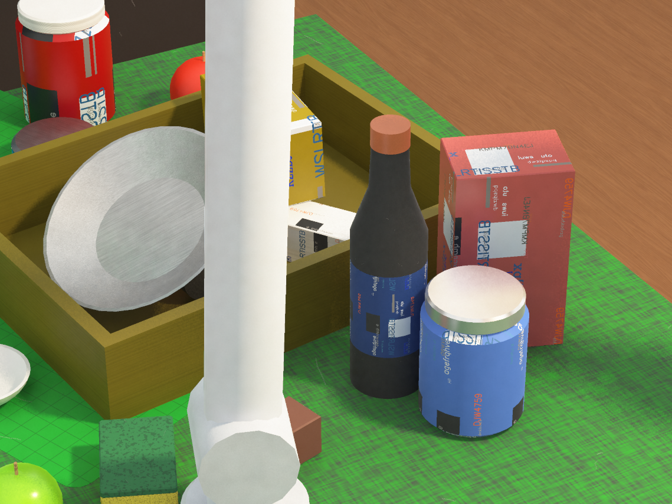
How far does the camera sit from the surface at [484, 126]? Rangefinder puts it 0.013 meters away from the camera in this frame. 0.013 meters can't be right. It looks like about 3.16 meters.
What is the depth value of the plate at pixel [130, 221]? 1.69 meters
